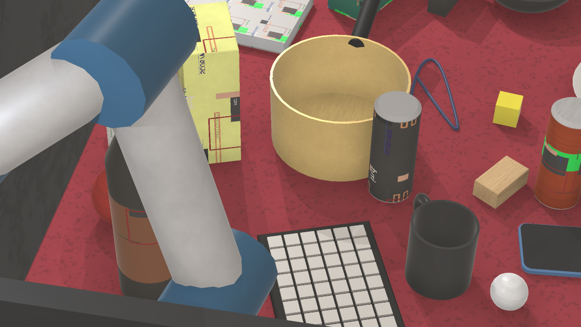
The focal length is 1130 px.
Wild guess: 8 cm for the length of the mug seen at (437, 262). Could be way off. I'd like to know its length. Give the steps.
Depth ~ 122.4 cm
Opposite edges: (432, 299), (449, 200)
Size in the image = sqrt((449 - 432)**2 + (299 - 200)**2) = 100 px
True size = depth * size in the image / focal length = 122.4 * 100 / 1130 = 10.8 cm
